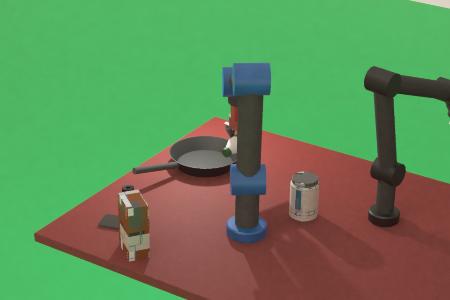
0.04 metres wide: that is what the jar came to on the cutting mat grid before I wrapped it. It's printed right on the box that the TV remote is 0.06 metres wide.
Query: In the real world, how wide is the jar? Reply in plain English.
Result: No need to estimate: it's 0.04 metres.
